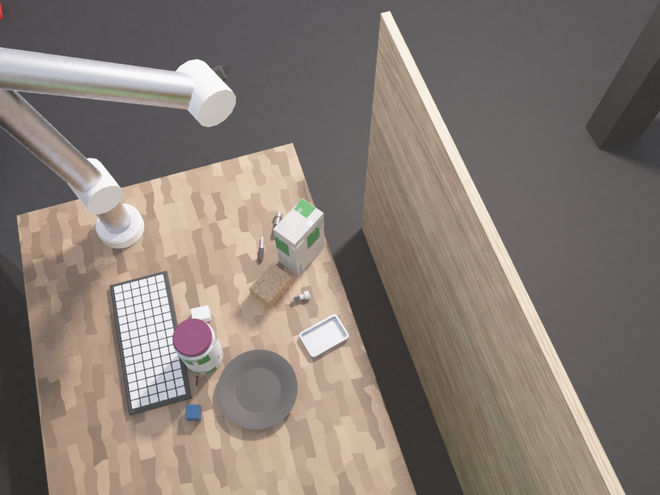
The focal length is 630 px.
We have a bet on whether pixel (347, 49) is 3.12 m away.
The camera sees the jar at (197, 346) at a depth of 1.24 m.
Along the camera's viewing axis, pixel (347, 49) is 2.55 m out.
